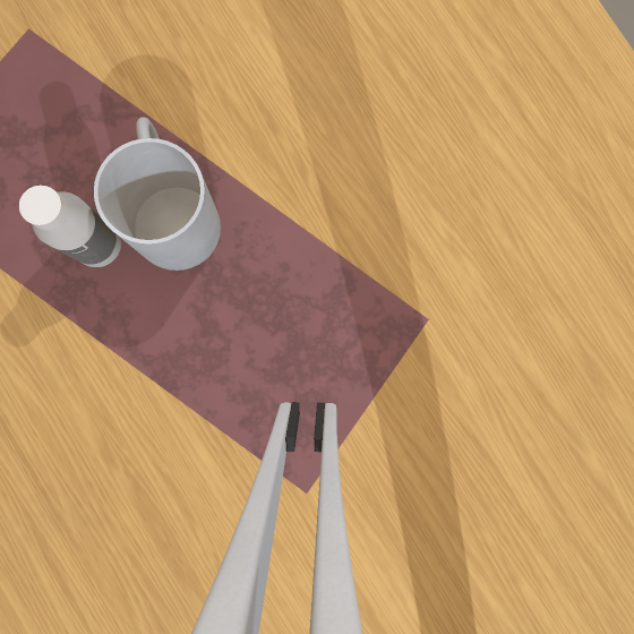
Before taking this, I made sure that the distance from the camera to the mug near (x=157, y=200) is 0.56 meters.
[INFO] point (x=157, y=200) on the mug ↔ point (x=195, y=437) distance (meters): 0.246
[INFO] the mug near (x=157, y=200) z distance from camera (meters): 0.56
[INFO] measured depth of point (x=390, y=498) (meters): 0.548
